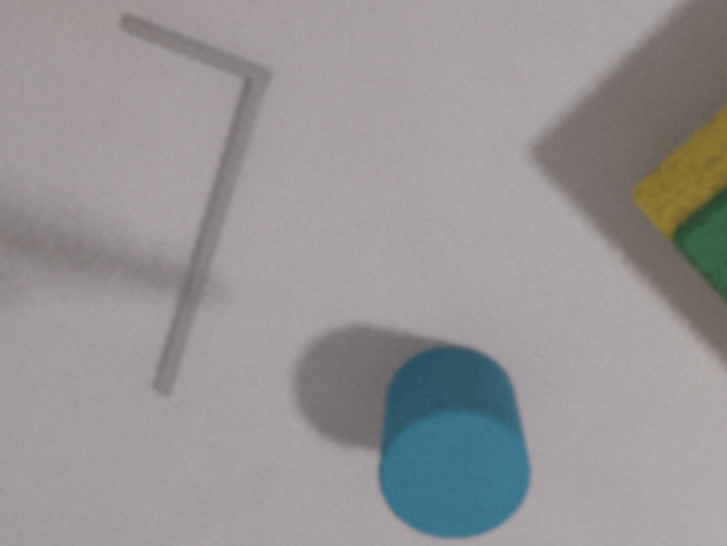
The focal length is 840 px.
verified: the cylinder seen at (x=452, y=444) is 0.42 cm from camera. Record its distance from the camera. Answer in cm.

That 0.42 cm doesn't fit this picture. I'd estimate 18.1 cm.

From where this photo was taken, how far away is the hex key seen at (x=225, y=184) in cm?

19.8 cm, roughly.

